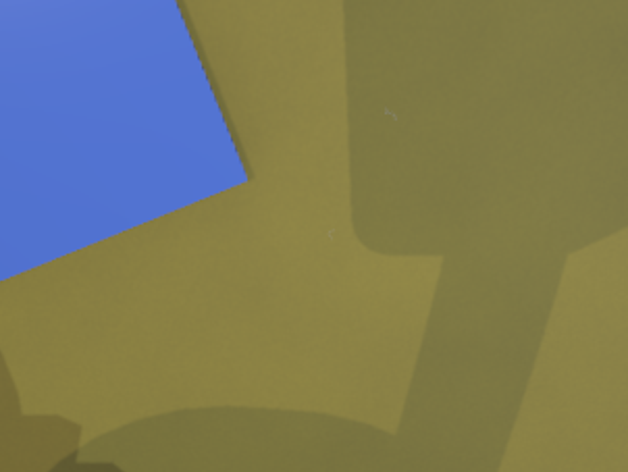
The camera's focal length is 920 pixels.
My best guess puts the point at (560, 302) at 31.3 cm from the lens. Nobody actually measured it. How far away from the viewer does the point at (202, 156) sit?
13.3 cm
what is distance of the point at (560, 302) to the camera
15.6 cm
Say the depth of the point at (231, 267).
14.6 cm
